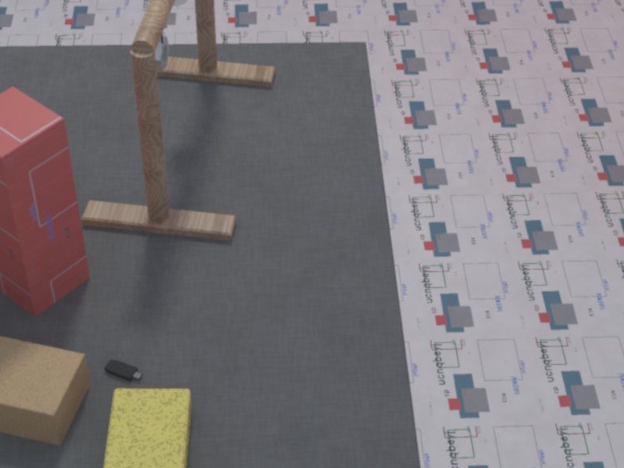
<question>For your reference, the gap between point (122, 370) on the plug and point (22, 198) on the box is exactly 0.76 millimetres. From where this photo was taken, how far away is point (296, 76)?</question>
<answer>1493 millimetres</answer>
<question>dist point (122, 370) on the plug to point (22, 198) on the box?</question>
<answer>I think there's been a mix-up: it looks like 187 millimetres, not 0.76 millimetres.</answer>
